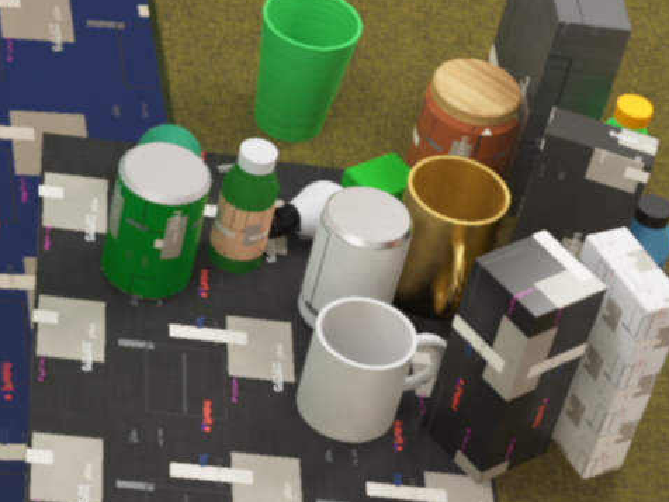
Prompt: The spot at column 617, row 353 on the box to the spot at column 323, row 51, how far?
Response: They're about 0.41 metres apart.

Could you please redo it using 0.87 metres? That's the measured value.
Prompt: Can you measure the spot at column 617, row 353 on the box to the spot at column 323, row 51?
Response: Straight line: 0.87 metres.

